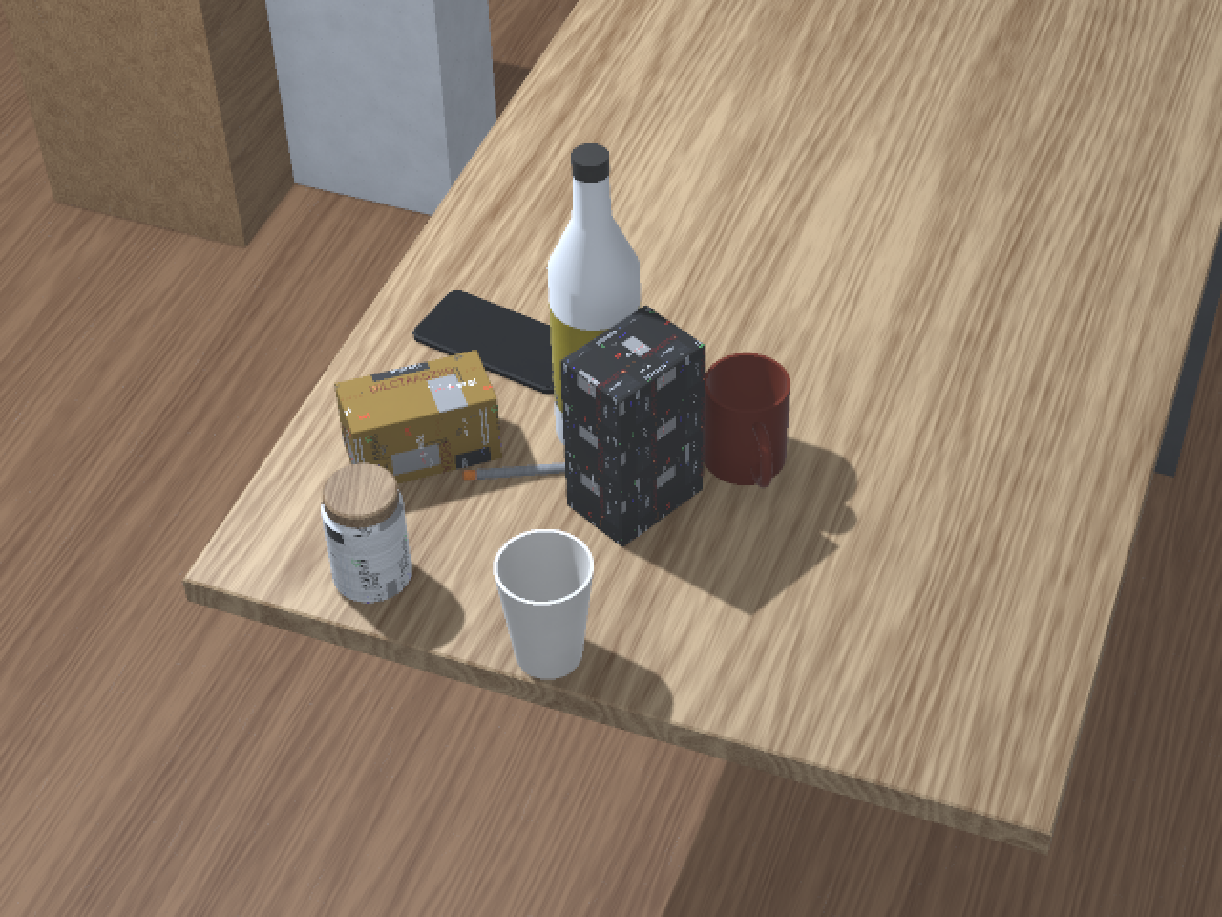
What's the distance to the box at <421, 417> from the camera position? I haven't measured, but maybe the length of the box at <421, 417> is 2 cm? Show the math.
Actual size ≈ 13.2 cm
Edge pixels: (345, 438), (497, 402)
Apparent size = √((497 − 345)² + (438 − 402)²) = 156 px
Focal length ≈ 2100 px
Depth = focal length × actual size ÷ apparent size = 2100 × 13.2 ÷ 156 = 177.7 cm
